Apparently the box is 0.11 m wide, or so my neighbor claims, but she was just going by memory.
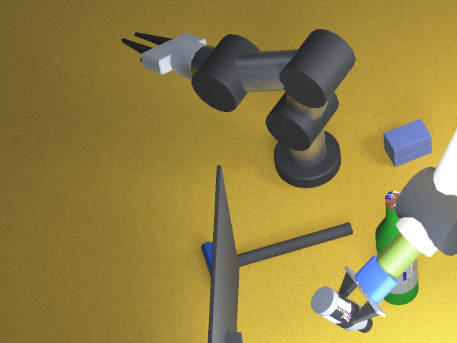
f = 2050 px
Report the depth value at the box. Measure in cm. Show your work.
True size ~ 9.3 cm
Endpoints: (386, 151), (429, 134)
Apparent size = sqrt((429 - 386)**2 + (151 - 134)**2) = 46 px
Distance = focal length * true size / apparent size = 2050 * 9.3 / 46 = 414.5 cm
